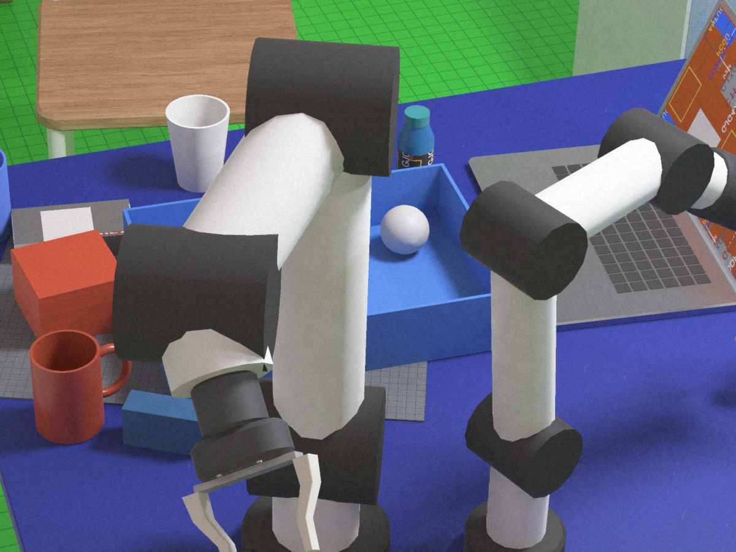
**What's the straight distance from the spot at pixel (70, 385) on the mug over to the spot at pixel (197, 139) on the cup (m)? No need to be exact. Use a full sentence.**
As the crow flies, the spot at pixel (70, 385) on the mug to the spot at pixel (197, 139) on the cup is 0.5 metres.

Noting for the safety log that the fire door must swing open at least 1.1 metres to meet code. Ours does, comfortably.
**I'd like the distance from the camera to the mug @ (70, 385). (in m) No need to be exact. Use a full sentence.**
The z-distance from the camera to the mug @ (70, 385) is 2.1 metres.

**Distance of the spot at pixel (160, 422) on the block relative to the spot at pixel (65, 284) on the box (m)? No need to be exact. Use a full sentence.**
From the spot at pixel (65, 284) on the box to the spot at pixel (160, 422) on the block it is 0.2 metres.

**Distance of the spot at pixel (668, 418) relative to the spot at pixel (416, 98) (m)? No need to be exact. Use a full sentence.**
The Euclidean distance from the spot at pixel (416, 98) to the spot at pixel (668, 418) measures 2.1 metres.

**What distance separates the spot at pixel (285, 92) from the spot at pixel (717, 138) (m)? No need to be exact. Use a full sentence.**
The 3D distance between the spot at pixel (285, 92) and the spot at pixel (717, 138) comes to 0.9 metres.

